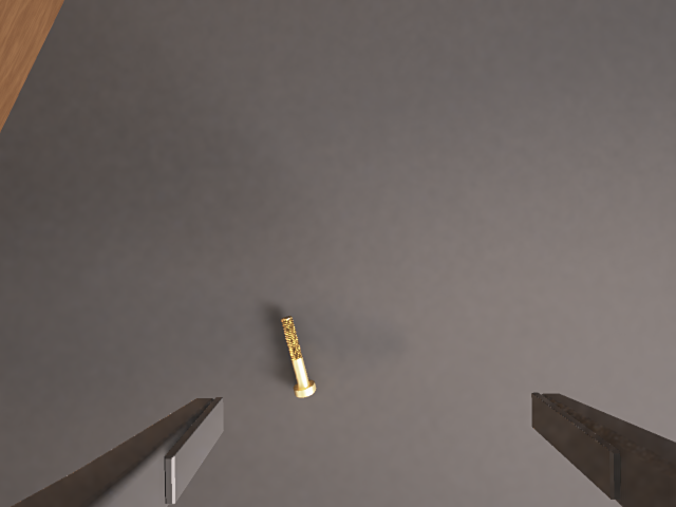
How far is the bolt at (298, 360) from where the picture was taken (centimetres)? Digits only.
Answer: 17.5
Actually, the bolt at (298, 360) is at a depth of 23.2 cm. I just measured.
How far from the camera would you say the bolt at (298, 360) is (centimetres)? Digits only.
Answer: 23.2
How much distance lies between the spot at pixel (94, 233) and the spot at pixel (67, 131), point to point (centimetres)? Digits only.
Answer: 7.1
